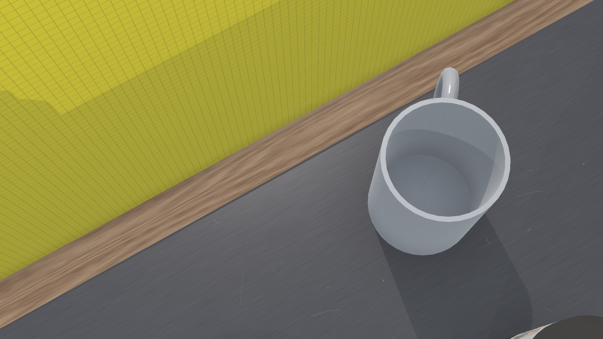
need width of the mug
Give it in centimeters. around 7.4cm
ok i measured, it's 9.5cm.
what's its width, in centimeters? 9.5cm
